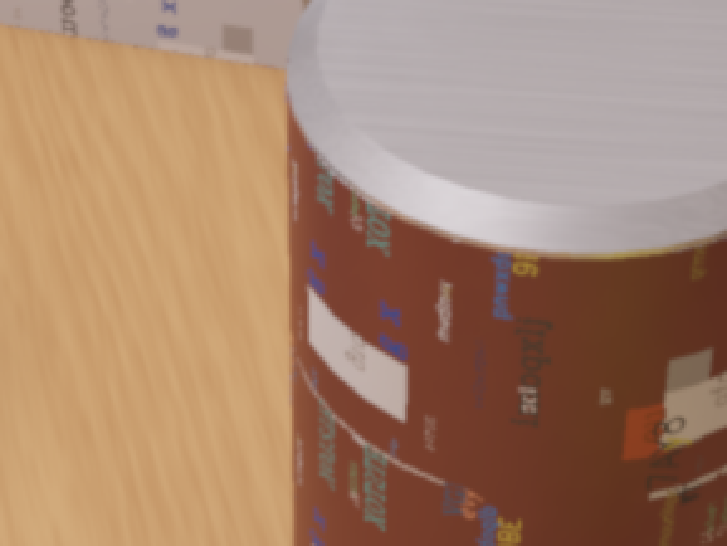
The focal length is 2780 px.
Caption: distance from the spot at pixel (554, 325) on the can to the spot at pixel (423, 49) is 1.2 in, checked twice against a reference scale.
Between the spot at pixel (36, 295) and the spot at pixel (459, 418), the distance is 4.2 in.
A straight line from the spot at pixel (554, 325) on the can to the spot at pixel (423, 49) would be 1.2 in long.
